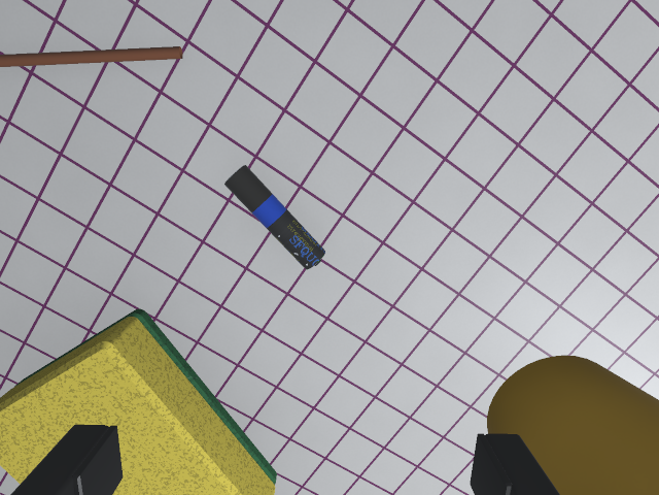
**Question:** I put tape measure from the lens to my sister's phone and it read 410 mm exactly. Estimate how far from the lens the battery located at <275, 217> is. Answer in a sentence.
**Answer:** It's 139 mm away.

